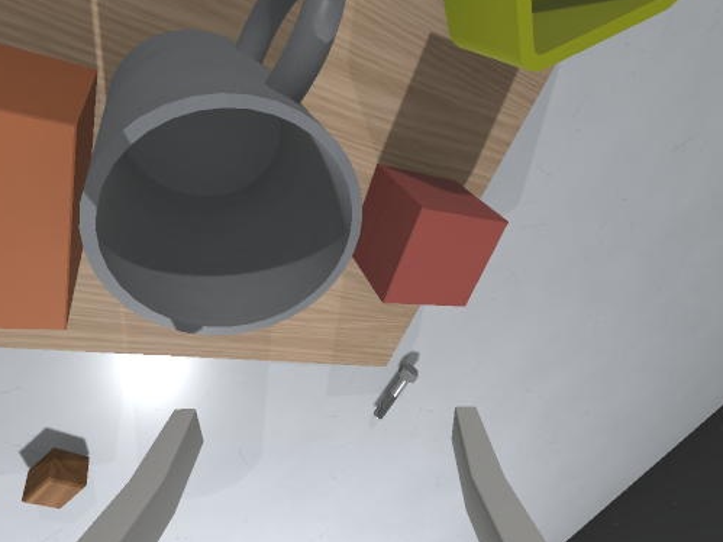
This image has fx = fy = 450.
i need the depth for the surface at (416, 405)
Approximately 35.3 centimeters.
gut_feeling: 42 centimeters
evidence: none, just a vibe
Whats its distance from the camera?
Approximately 35.3 centimeters.
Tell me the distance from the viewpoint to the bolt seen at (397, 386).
Approximately 31.7 centimeters.
